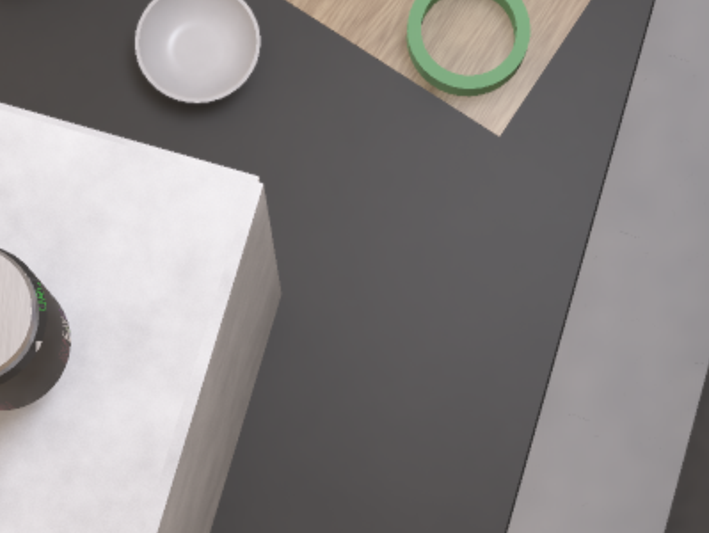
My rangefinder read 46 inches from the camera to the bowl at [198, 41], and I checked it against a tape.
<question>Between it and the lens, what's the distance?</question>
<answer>46 inches.</answer>
